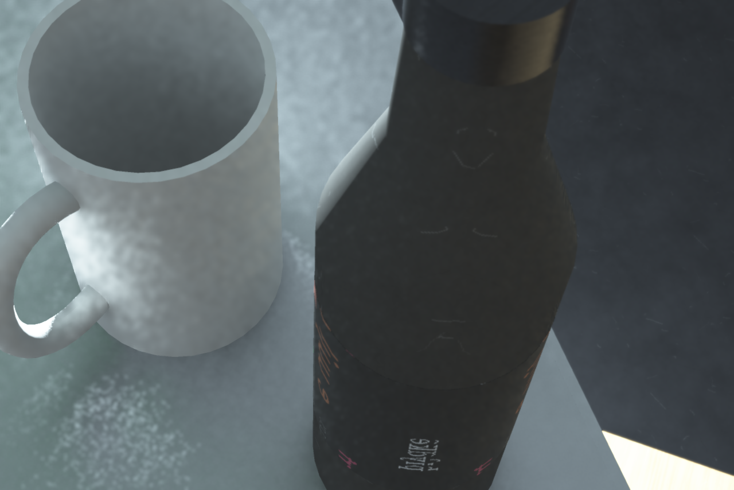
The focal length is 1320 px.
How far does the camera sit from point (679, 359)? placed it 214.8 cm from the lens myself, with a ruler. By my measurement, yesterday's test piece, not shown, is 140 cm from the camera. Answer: 214.8 cm.
